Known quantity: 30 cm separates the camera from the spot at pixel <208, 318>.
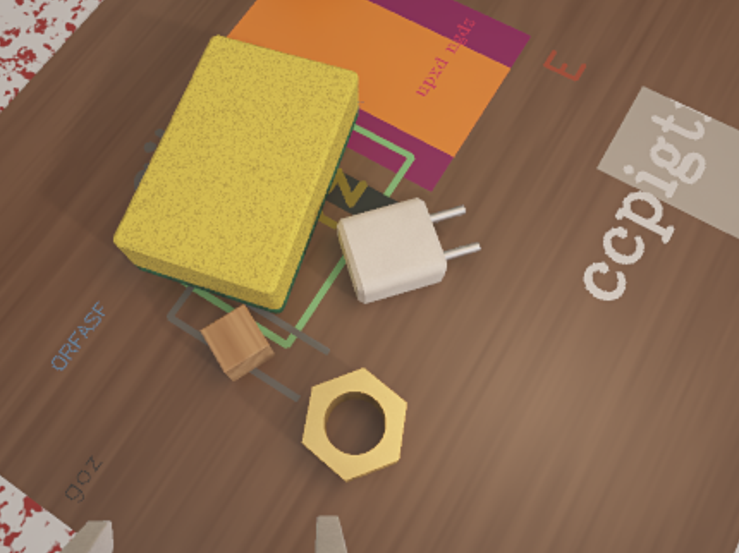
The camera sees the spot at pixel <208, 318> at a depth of 30 cm.
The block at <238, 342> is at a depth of 27.4 cm.
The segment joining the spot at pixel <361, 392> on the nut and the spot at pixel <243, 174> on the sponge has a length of 10.7 cm.
